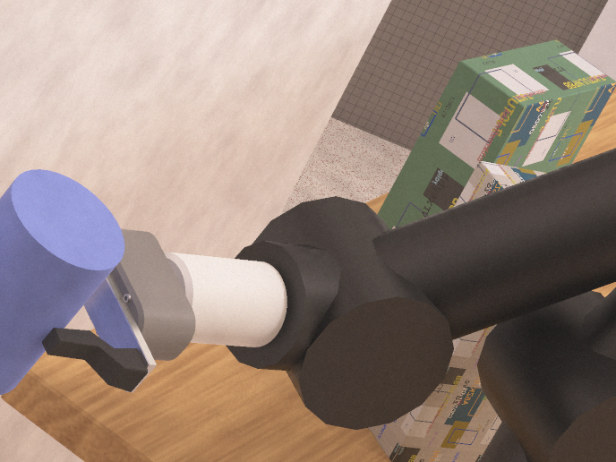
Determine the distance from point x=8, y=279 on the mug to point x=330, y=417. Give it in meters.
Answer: 0.27
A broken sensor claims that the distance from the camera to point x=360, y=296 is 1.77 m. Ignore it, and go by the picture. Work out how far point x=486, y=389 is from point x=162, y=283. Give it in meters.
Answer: 0.26
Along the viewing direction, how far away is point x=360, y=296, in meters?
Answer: 1.62
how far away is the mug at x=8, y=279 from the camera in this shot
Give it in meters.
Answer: 1.47
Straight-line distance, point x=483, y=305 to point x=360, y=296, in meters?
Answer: 0.08
